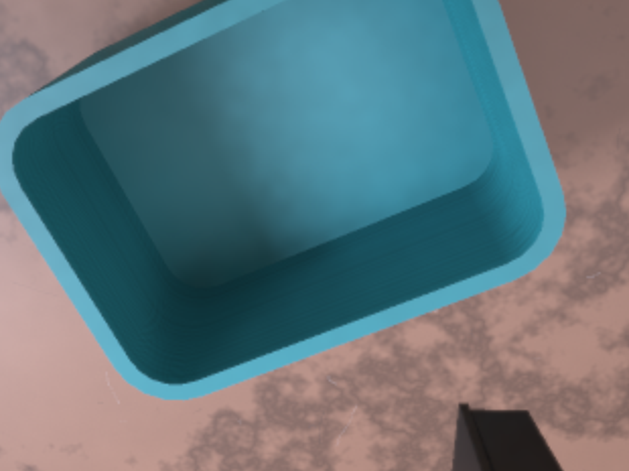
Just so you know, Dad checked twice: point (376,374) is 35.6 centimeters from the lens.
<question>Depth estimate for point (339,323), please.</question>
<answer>Point (339,323) is at a depth of 25.8 centimeters.</answer>
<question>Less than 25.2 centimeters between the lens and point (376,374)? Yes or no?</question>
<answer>No</answer>
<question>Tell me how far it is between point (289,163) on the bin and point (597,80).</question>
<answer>The straight-line distance between point (289,163) on the bin and point (597,80) is 12.7 centimeters.</answer>
